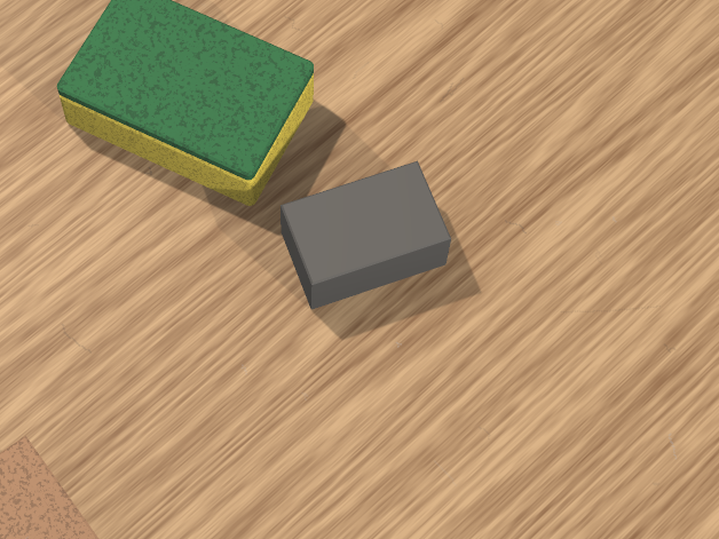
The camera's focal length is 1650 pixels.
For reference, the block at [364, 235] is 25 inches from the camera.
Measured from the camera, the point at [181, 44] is 26 inches away.
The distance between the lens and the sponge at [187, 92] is 26 inches.
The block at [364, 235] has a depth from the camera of 25 inches.
